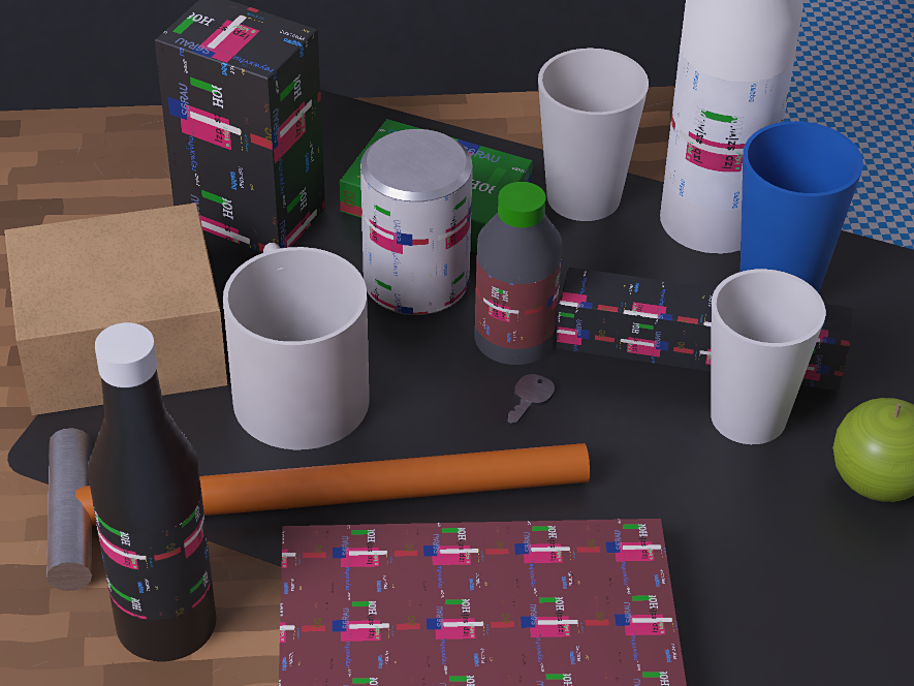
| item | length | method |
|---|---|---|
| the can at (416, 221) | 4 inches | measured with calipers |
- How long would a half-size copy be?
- It works out to 2 inches.
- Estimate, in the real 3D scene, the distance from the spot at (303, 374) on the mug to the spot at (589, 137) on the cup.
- Measured in 3D, the distance from the spot at (303, 374) on the mug to the spot at (589, 137) on the cup is 9.1 inches.
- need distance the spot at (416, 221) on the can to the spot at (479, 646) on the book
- The vector from the spot at (416, 221) on the can to the spot at (479, 646) on the book has a length of 9.7 inches.
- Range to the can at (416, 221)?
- Measured from the camera, the can at (416, 221) is 40.2 inches away.
